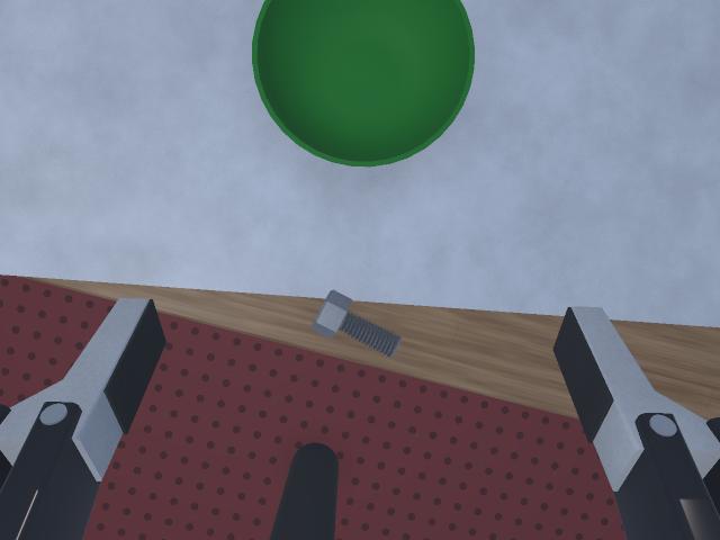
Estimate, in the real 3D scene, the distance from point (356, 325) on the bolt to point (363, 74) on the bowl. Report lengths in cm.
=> 16 centimetres or so.
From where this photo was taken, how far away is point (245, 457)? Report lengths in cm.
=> Looks like 97 centimetres.
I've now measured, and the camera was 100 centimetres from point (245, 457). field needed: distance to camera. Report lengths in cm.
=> 100 centimetres from the camera.
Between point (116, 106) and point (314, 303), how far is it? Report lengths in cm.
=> I get 19 centimetres.
